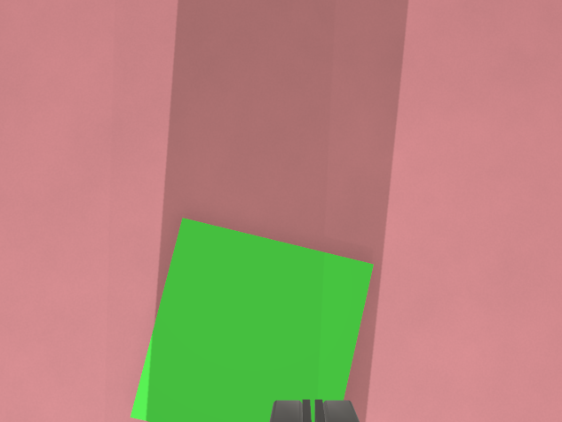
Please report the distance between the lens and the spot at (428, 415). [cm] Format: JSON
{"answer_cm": 20.7}
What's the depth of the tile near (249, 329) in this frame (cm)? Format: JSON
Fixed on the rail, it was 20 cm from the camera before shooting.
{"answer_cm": 20}
